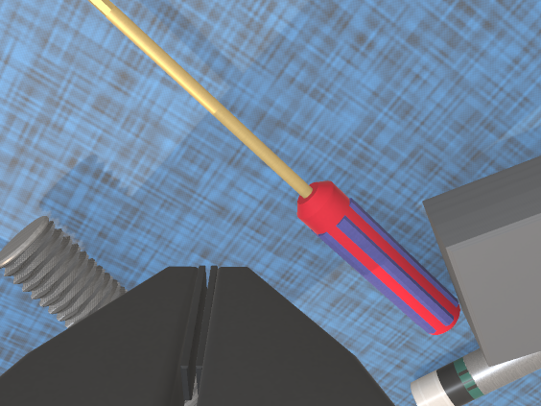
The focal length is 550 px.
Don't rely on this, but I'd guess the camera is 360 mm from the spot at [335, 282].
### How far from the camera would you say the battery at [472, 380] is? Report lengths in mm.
186mm.

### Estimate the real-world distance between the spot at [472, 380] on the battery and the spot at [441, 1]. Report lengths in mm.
124mm.

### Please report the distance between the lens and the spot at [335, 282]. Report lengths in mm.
181mm.

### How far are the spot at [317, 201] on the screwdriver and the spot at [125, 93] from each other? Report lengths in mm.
60mm.

